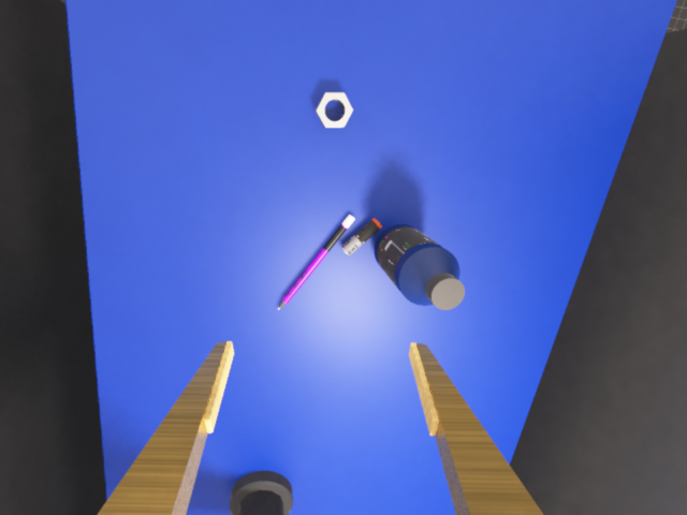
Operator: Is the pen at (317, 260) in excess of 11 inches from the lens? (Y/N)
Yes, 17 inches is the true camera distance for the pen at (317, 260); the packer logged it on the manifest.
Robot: Y
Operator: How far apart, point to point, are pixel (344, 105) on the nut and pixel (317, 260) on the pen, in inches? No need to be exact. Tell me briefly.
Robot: From pixel (344, 105) on the nut to pixel (317, 260) on the pen it is 7 inches.
